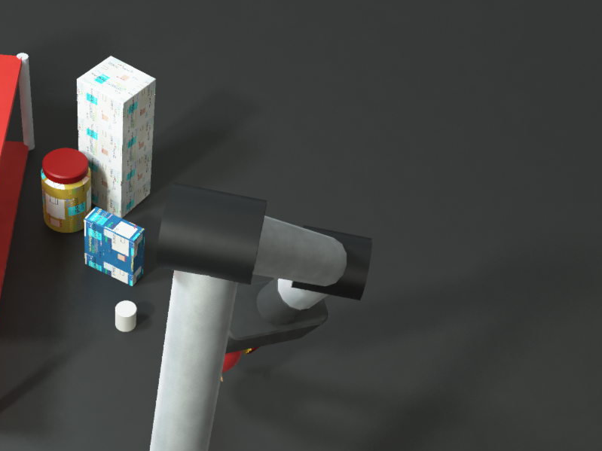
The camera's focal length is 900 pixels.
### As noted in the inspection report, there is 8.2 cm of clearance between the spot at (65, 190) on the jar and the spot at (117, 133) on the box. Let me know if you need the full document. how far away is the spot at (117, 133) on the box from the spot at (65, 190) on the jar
8.2 cm

